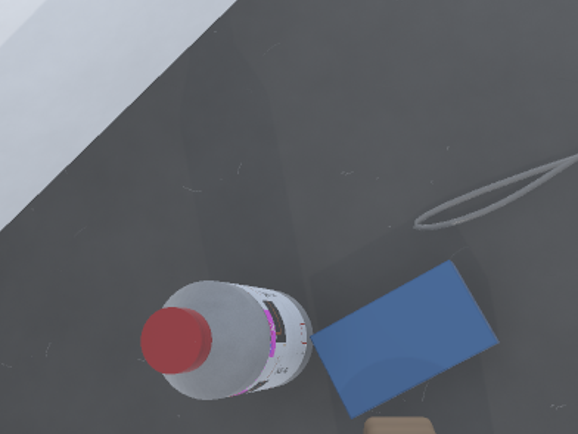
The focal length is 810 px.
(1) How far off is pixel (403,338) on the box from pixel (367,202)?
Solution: It's about 88 millimetres.
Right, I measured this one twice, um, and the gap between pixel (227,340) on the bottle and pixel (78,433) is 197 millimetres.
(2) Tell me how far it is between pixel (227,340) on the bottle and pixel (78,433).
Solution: I get 197 millimetres.
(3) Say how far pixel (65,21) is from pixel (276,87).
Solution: I get 436 millimetres.
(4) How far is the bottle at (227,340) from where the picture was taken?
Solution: That's 386 millimetres.
